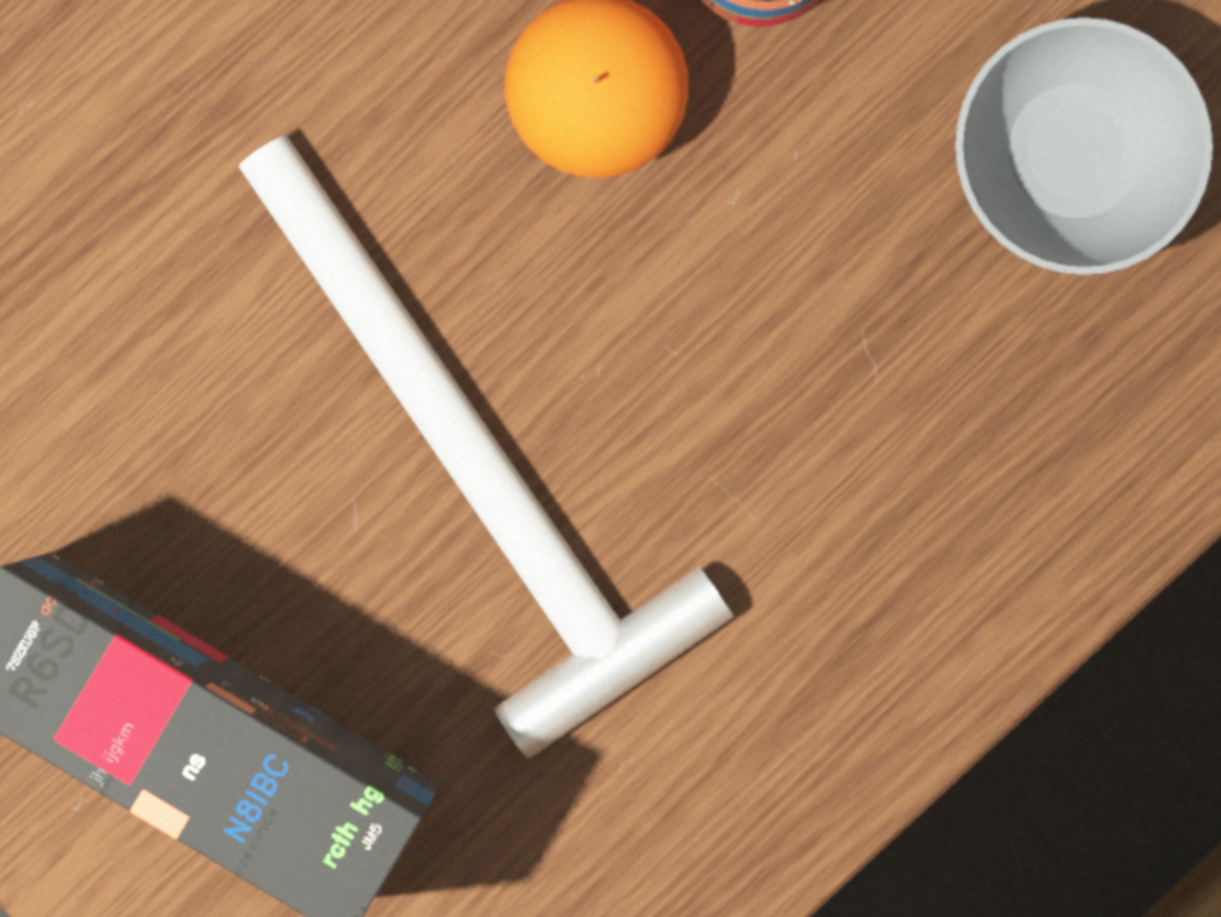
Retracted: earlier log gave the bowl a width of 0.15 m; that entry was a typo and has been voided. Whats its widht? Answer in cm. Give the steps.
Depth ≈ 212.9 cm
Edge pixels: (994, 236), (1174, 56)
Apparent span = √((1174 - 994)² + (236 - 56)²) = 255 px
Focal length ≈ 4850 px
Actual span = depth · apparent span / focal length = 212.9 · 255 / 4850 = 11.2 cm
